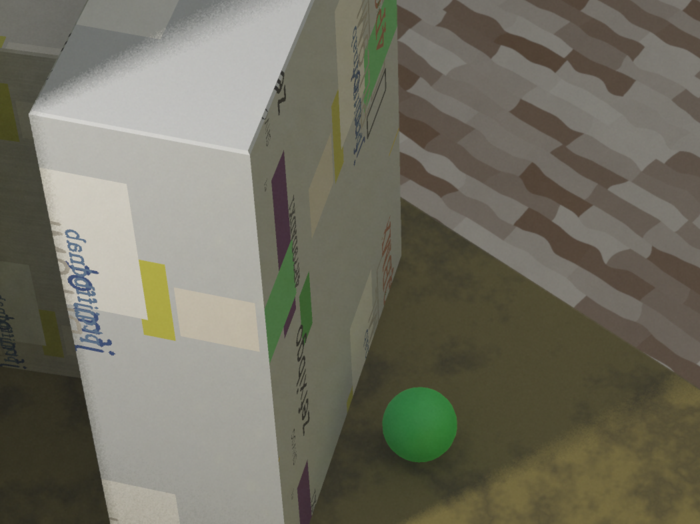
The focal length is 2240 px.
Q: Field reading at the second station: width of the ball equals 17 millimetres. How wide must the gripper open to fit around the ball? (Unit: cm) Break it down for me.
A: Real span = 1.7 cm, as given
There's nothing to calculate: the width is 1.7 cm.
